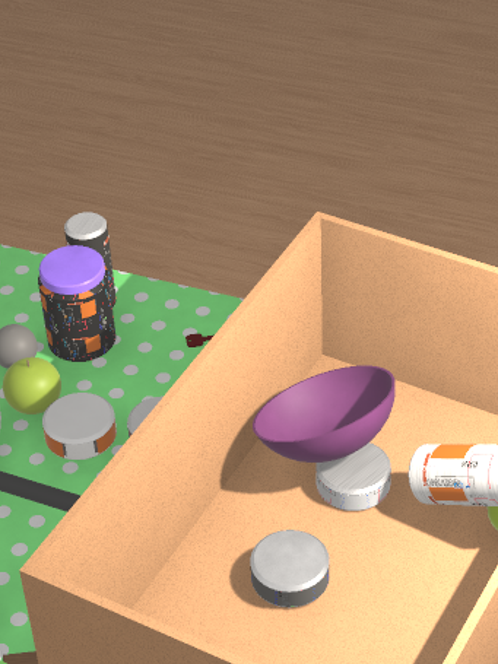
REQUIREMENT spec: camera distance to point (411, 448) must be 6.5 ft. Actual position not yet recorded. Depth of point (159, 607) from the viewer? 5.8 ft.
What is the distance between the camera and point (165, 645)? 4.8 ft.
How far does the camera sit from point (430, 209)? 10.6 ft.
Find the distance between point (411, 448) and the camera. 6.3 ft.
